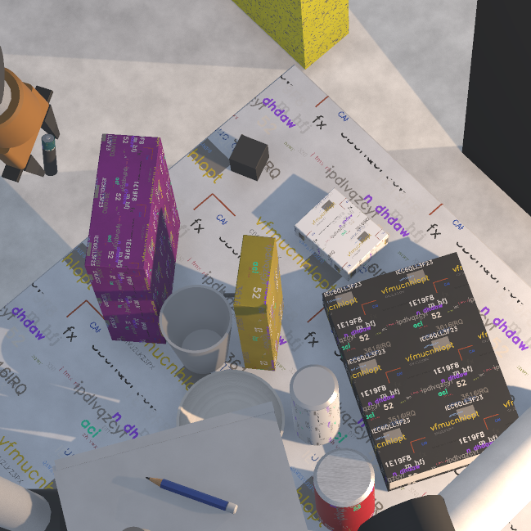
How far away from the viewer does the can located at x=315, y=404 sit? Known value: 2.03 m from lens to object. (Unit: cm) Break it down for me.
Distance from the camera = 203.0 cm (your figure)
There's nothing to calculate: the depth is 203.0 cm.
